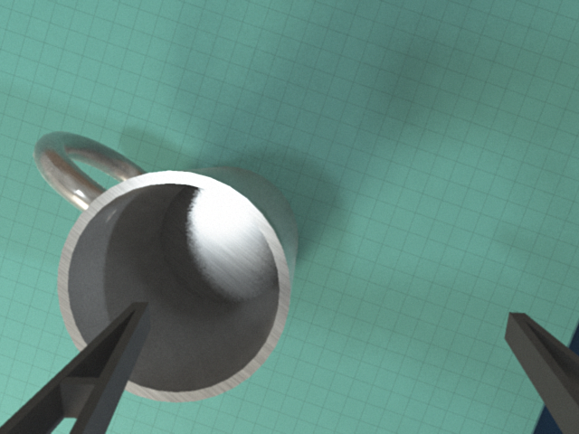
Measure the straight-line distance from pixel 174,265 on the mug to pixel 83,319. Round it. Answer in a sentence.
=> Between pixel 174,265 on the mug and pixel 83,319, the distance is 4 in.
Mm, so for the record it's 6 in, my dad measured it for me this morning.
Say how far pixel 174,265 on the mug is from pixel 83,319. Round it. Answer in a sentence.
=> Going straight from pixel 174,265 on the mug to pixel 83,319 covers 6 in.
